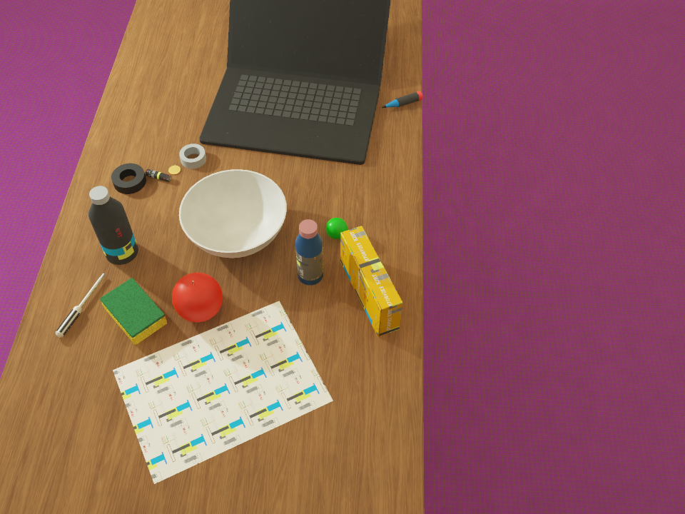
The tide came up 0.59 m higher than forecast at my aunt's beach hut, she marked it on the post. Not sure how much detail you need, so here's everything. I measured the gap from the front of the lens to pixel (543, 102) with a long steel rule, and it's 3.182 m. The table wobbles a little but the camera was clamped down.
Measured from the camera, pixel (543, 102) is 3.182 m away.
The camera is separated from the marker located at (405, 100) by 1.886 m.
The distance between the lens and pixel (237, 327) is 1.52 m.
